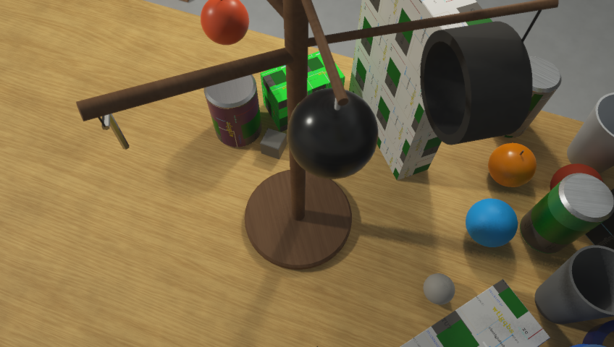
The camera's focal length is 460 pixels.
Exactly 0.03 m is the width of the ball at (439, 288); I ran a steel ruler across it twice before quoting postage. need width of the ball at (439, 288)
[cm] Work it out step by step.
Physical span ≈ 3.0 cm (as stated)
There's nothing to calculate: the width is 3.0 cm.
